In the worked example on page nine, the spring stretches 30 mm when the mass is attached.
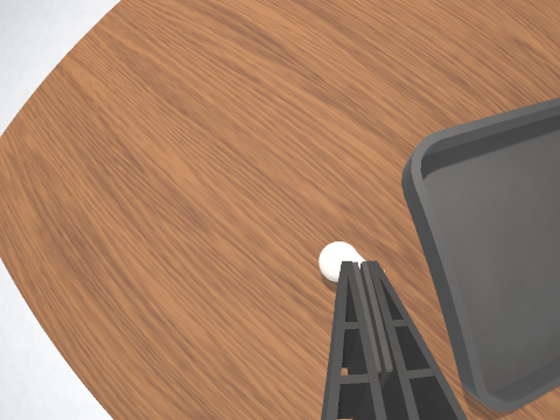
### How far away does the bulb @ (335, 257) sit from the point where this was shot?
264 mm

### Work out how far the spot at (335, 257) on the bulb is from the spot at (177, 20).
320 mm

